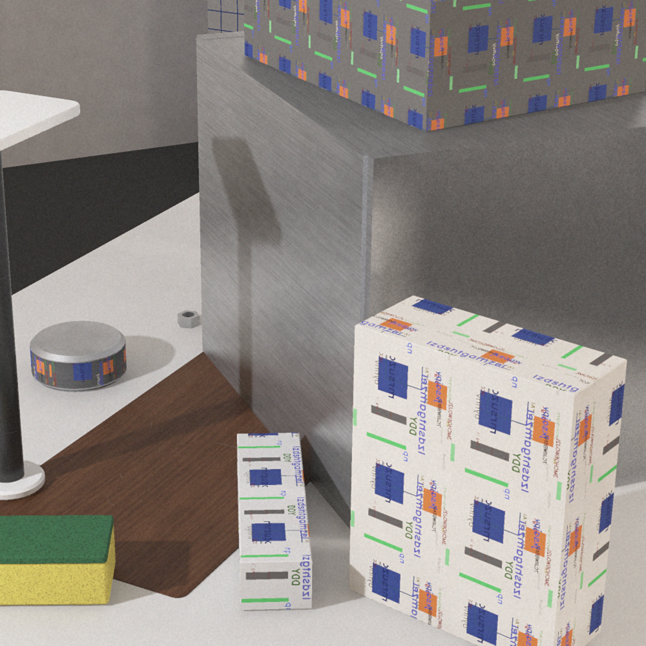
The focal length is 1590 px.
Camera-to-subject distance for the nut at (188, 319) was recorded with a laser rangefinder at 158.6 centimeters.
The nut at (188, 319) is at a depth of 158.6 centimeters.
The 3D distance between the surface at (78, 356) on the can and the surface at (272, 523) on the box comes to 35.2 centimeters.
